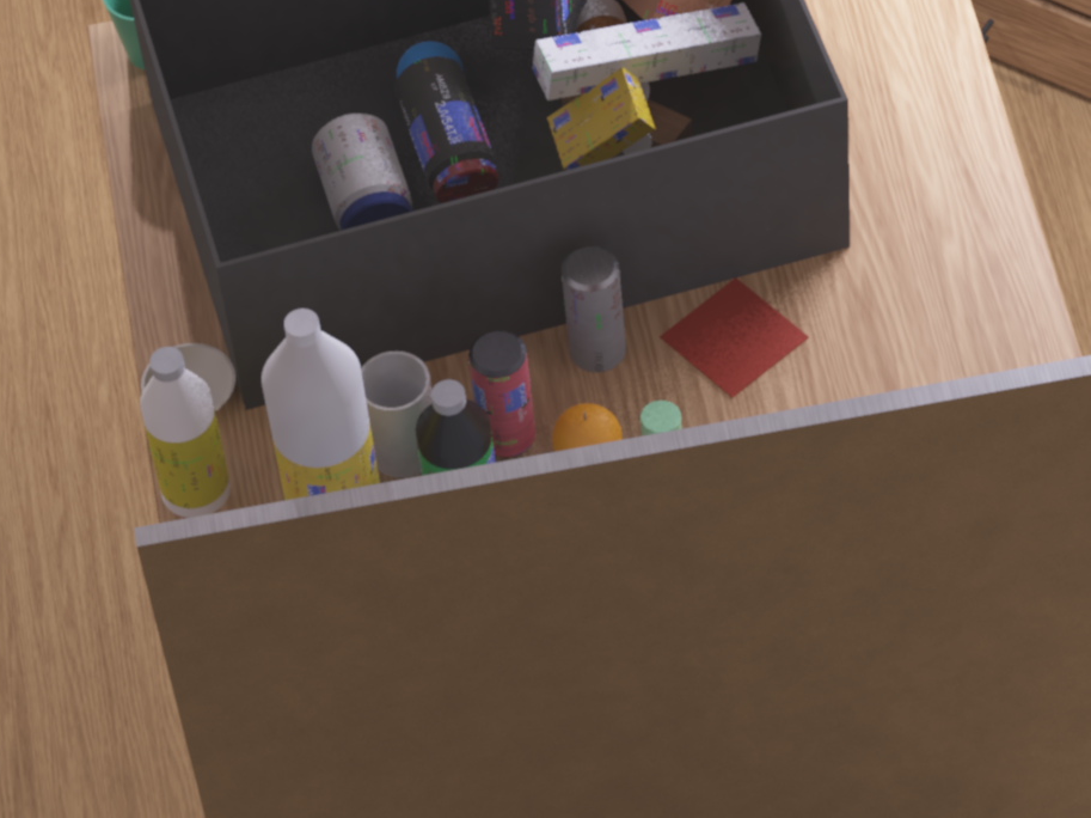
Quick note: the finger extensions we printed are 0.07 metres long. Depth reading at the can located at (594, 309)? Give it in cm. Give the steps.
Actual span ≈ 5.2 cm
Edges: (566, 311), (622, 307)
Span in the image = √((622 - 566)² + (311 - 307)²) = 56 px
Focal length ≈ 4290 px
Distance from the camera = focal length · actual span / span in the image = 4290 · 5.2 / 56 = 398.4 cm
